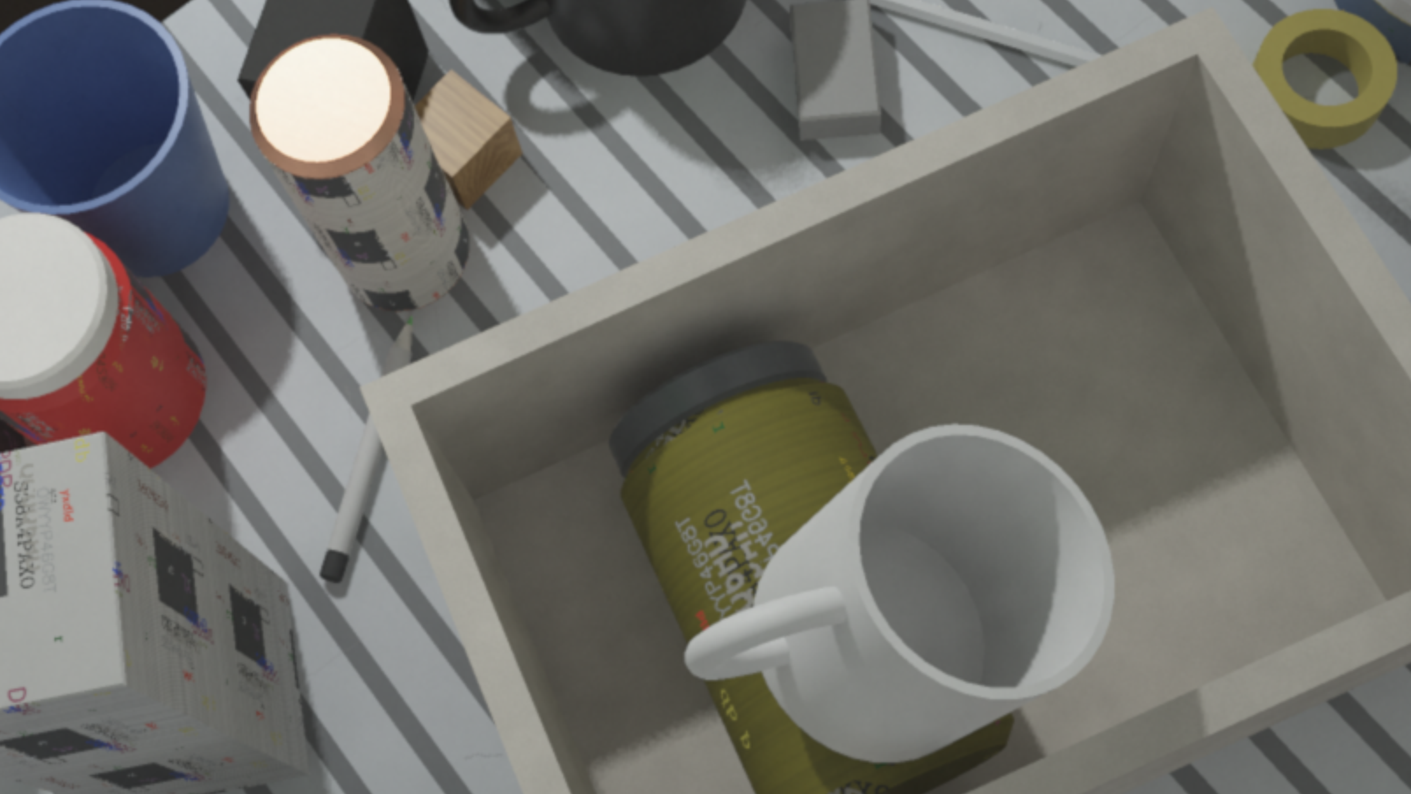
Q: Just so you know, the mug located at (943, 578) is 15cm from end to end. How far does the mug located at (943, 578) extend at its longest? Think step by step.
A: True span ≈ 15.0 cm, as given
No estimate is needed, so the answer is 15.0 cm.
